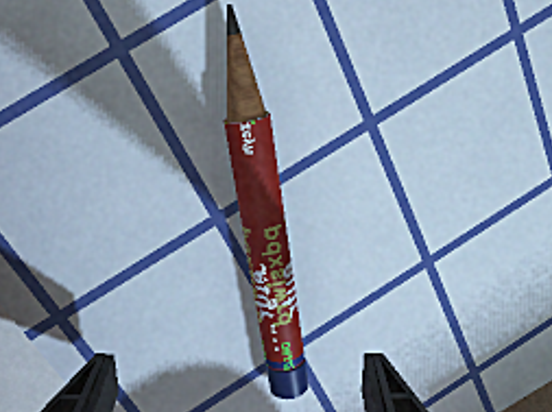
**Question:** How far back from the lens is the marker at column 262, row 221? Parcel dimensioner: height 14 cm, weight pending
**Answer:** The z-distance from the camera to the marker at column 262, row 221 is 19.8 cm.

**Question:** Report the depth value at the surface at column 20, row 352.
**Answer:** The camera sees the surface at column 20, row 352 at a depth of 19.8 cm.

